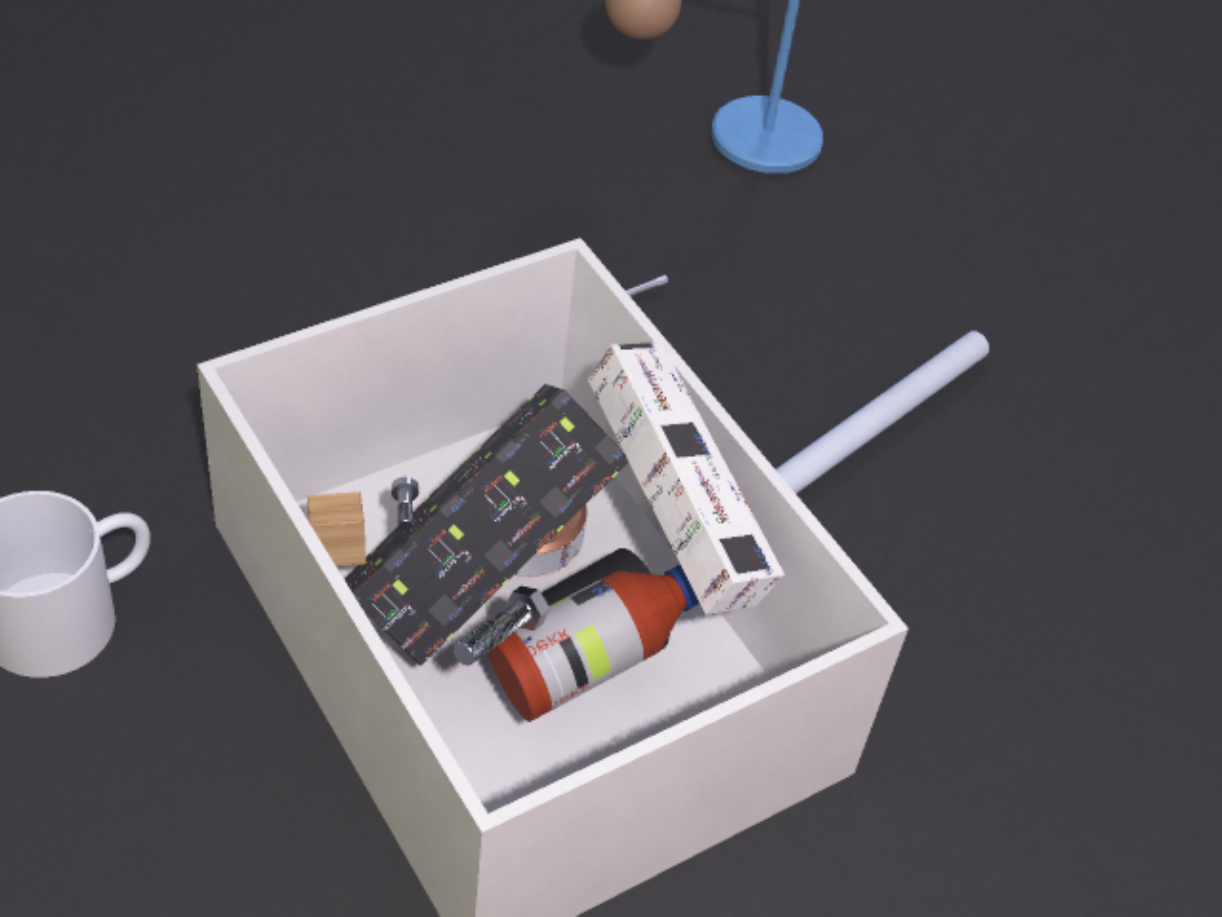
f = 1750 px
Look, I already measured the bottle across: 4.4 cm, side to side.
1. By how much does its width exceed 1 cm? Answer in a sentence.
That would be 3.4 cm.
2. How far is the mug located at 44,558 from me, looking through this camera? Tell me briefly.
93.9 cm from the camera.
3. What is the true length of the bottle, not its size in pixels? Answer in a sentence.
It's 10.6 cm long.
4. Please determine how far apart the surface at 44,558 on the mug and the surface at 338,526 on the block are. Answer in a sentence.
It comes to 16.9 cm.
